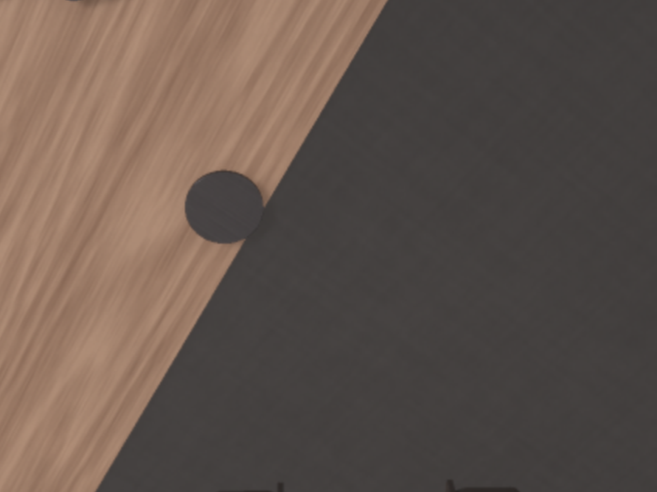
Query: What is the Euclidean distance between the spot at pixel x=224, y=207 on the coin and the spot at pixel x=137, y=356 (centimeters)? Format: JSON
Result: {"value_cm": 6.4}
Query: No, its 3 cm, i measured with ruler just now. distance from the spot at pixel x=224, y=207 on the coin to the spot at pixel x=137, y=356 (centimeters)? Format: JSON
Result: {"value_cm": 3}
